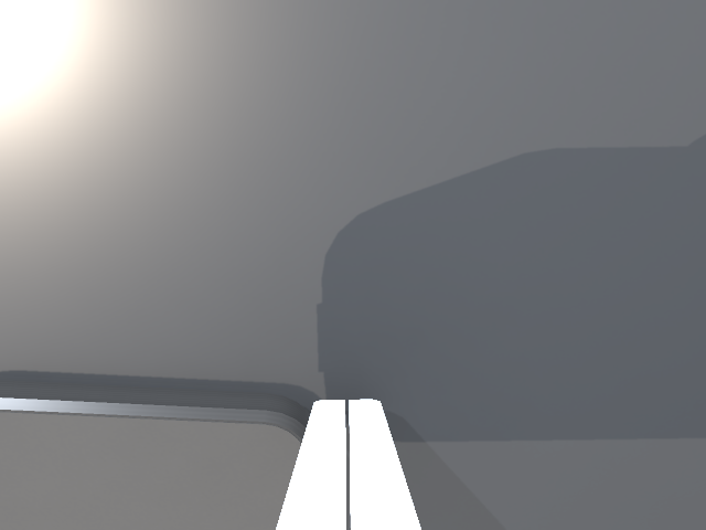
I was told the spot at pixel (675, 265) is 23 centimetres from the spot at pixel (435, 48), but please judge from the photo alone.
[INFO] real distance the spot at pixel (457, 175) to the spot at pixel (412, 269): 2 centimetres.
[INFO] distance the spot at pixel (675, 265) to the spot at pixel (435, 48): 6 centimetres.
